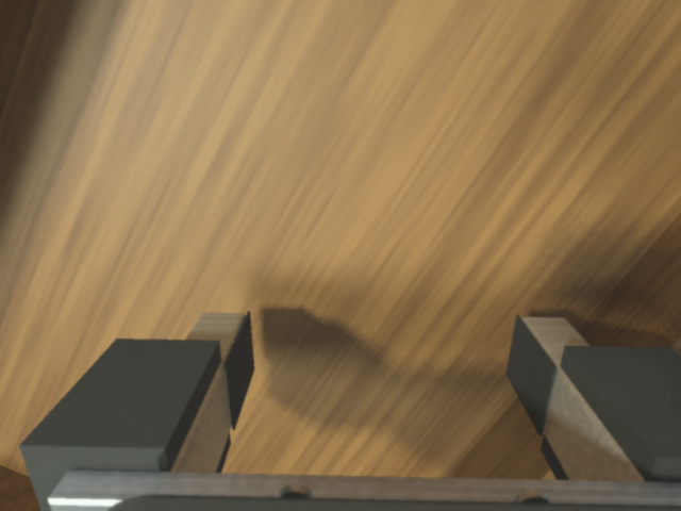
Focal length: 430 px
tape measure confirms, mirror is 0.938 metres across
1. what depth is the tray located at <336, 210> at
Roughly 0.131 metres from the viewpoint.
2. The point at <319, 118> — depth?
Estimated at 0.123 metres.
